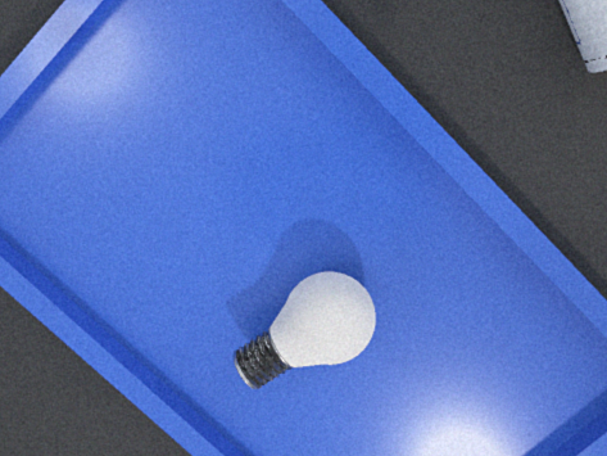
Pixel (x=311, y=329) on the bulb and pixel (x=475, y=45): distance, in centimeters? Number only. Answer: 9.3
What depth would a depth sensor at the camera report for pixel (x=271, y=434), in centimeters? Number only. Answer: 22.6
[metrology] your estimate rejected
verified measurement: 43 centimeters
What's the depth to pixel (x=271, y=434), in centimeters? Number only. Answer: 43
